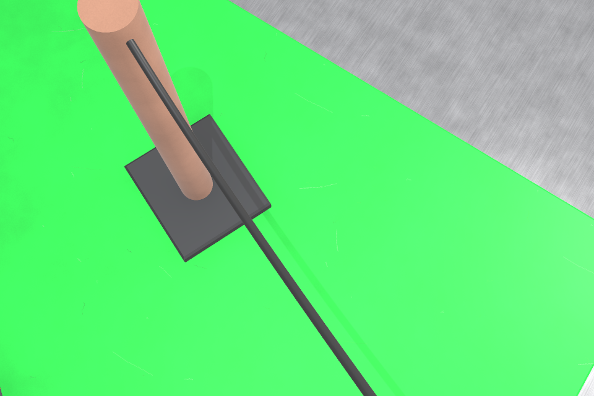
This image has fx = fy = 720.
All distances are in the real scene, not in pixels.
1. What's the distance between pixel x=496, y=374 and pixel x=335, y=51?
About 106.5cm apart.
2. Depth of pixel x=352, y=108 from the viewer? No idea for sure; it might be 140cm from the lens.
Depth: 66.5cm.
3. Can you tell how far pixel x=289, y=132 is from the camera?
The depth is 65.9cm.
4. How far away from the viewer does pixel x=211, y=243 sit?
The depth is 62.5cm.
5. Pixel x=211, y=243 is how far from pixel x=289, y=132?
Somewhere around 12.4cm.
